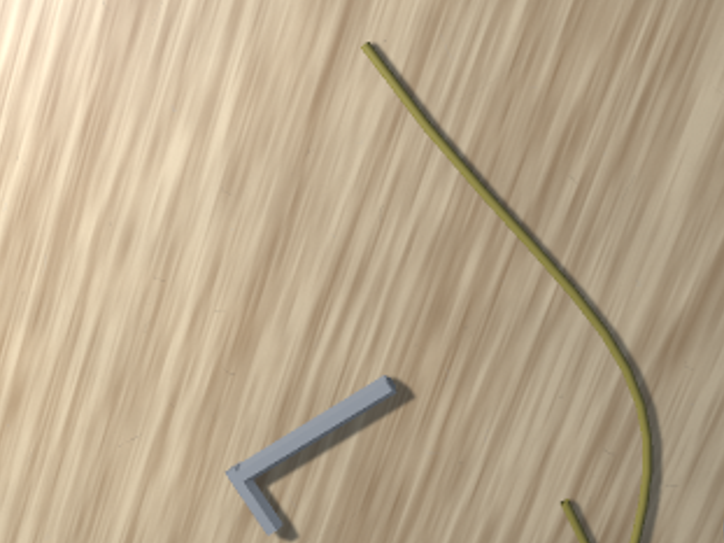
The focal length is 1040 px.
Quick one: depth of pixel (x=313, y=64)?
404 mm
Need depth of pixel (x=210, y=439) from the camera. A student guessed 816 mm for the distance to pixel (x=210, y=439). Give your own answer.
440 mm
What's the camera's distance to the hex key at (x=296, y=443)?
424 mm
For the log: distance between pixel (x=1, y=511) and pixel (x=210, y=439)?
103 mm
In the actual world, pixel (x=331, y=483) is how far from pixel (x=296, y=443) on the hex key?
24 mm
